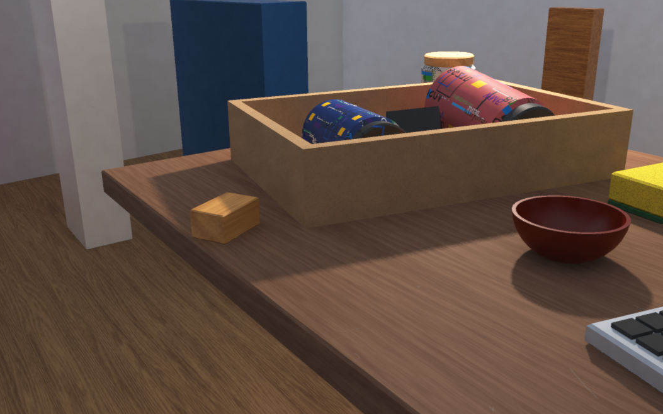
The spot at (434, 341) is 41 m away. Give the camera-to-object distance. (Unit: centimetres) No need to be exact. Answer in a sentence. It looks closer to 41 centimetres, so I'd double-check that 41 m.
